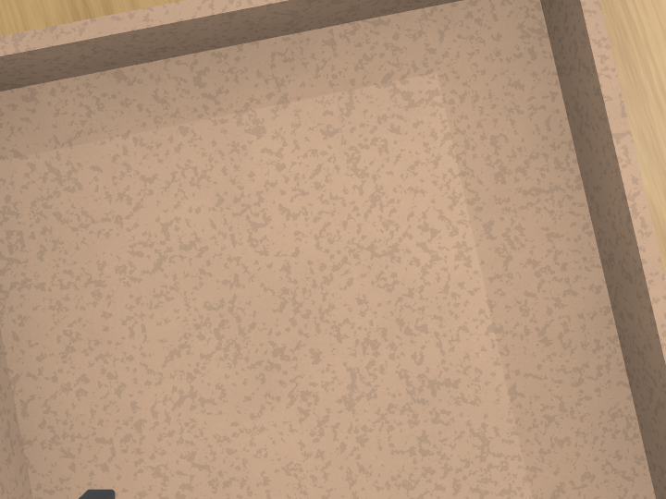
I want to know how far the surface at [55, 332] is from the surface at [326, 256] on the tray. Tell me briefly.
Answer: ~3.5 inches
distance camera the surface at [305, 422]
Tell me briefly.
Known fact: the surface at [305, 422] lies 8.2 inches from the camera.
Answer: 8.2 inches.
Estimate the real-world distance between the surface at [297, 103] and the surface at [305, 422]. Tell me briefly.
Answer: I get 4.1 inches.
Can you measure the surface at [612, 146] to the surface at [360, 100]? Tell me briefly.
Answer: It comes to 3.1 inches.
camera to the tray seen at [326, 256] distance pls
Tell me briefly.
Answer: The depth is 8.3 inches.
